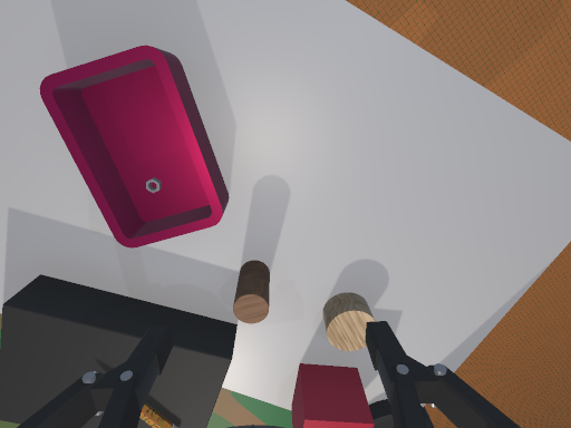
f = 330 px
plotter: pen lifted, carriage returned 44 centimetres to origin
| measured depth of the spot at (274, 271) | 28.2 centimetres. |
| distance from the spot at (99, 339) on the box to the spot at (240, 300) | 11.7 centimetres. |
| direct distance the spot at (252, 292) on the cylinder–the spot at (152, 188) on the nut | 10.9 centimetres. |
